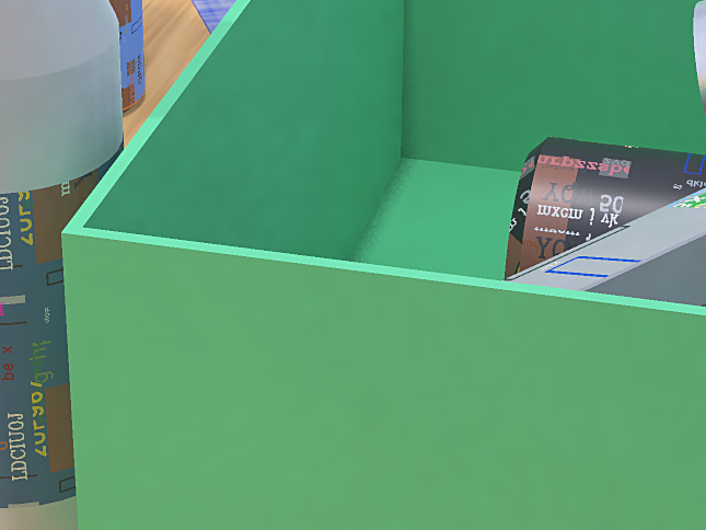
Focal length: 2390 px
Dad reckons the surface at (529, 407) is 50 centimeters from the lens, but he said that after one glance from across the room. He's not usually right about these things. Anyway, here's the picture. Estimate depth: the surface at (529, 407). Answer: It's roughly 62.1 centimeters from the lens.
